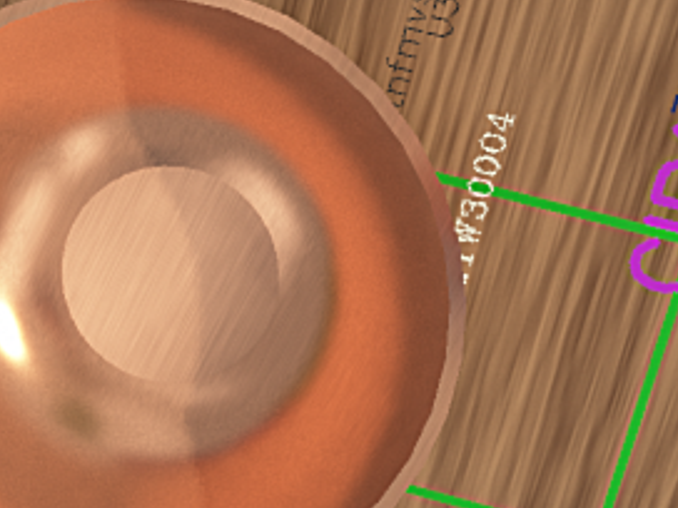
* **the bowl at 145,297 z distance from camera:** 32.4 cm
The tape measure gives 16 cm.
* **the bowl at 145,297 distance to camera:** 16 cm
